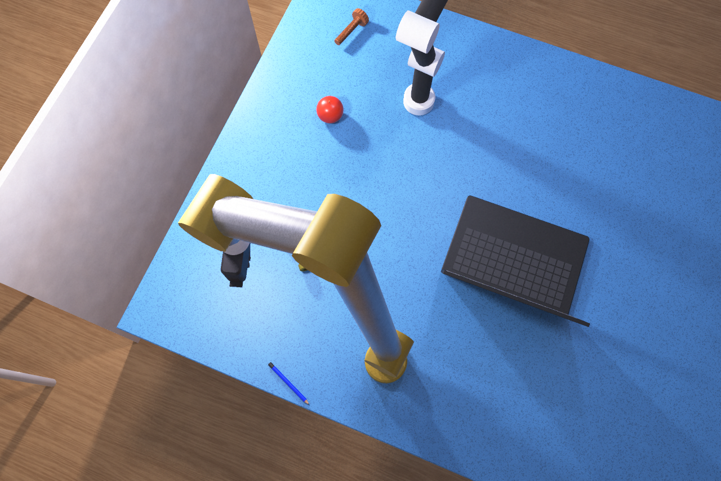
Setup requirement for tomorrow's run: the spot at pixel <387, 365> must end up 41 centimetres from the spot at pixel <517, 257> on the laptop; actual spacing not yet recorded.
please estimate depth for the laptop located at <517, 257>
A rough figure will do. Roughly 146 centimetres from the viewpoint.
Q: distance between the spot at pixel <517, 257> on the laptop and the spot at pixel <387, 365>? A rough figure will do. 47 centimetres or so.
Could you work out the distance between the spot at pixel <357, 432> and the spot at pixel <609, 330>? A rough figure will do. 104 centimetres
